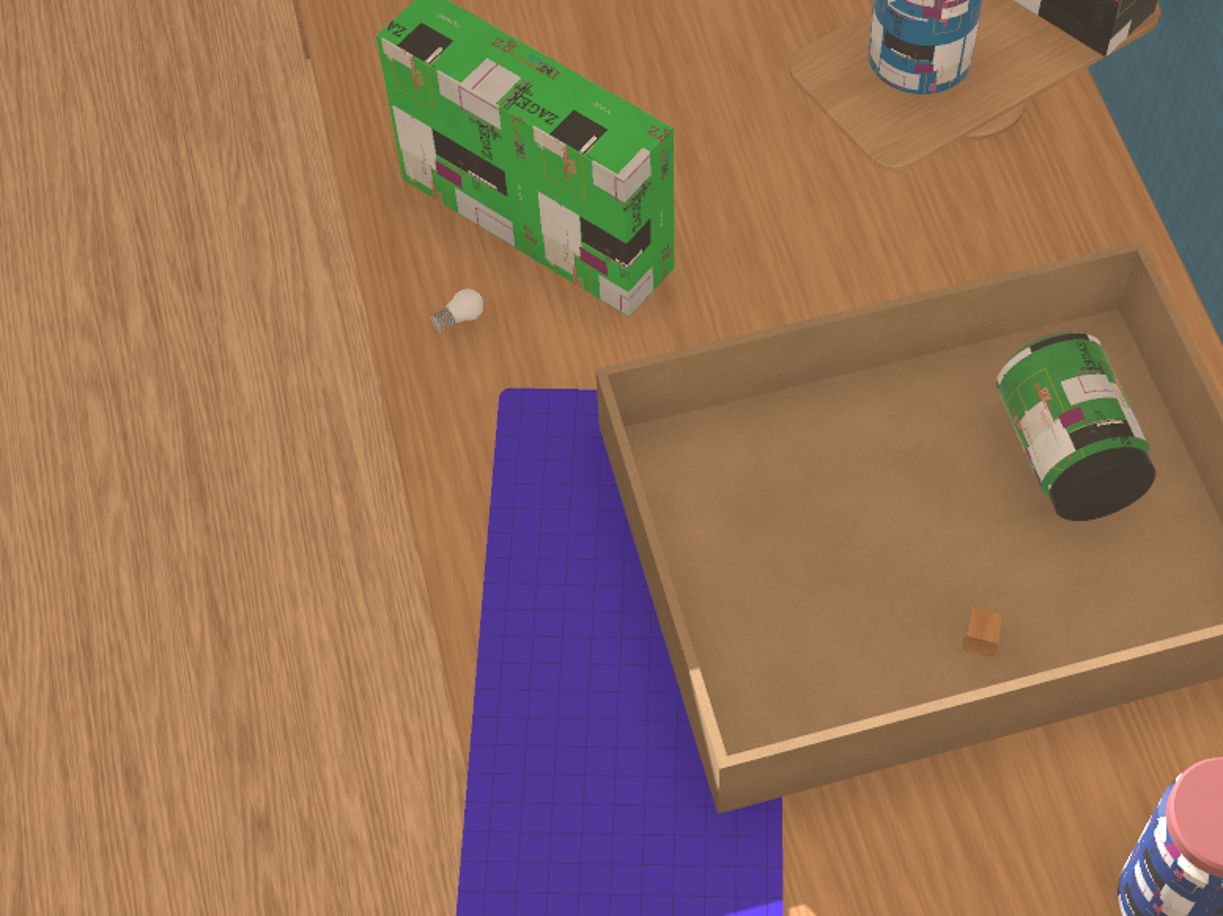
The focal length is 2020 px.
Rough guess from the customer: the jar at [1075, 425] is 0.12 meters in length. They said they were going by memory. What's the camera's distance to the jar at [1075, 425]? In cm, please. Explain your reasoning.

Physical size ≈ 12.8 cm
Endpoints: (1034, 340), (1115, 511)
Size in the image = √((1115 − 1034)² + (511 − 340)²) = 189 px
Distance = focal length × physical size / size in the image = 2020 × 12.8 / 189 = 136.8 cm
